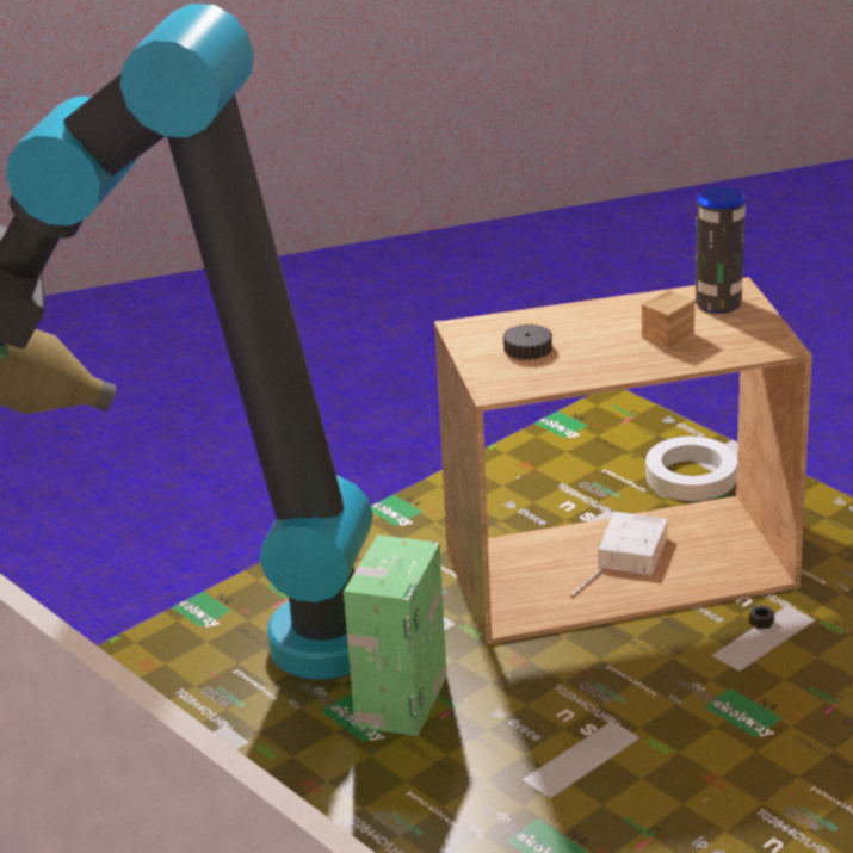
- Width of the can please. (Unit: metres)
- 0.05 meters.
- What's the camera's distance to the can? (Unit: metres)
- 2.21 meters.
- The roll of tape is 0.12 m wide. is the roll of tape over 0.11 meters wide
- Yes.
